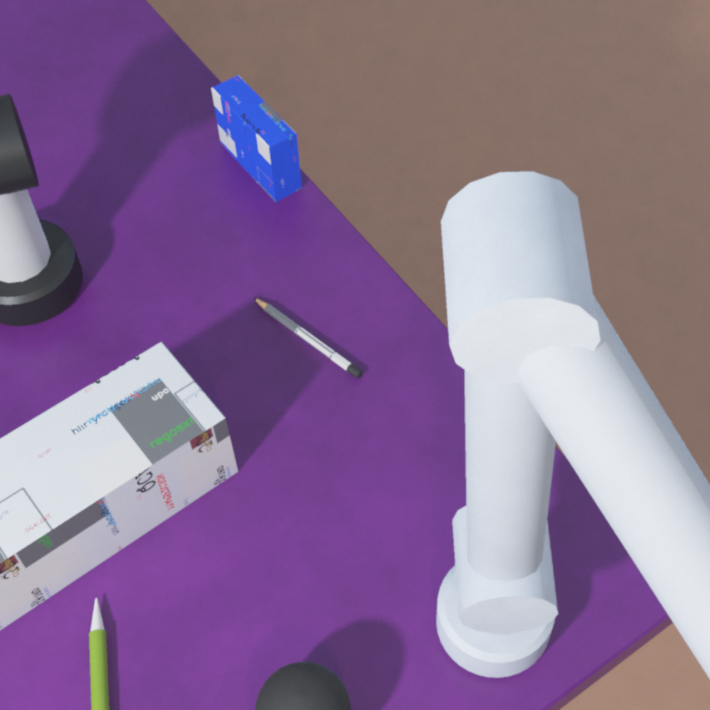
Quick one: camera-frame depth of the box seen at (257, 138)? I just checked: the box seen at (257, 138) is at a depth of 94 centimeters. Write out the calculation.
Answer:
Depth = 94.0 cm, as given
There's nothing to calculate: the depth is 94.0 cm.
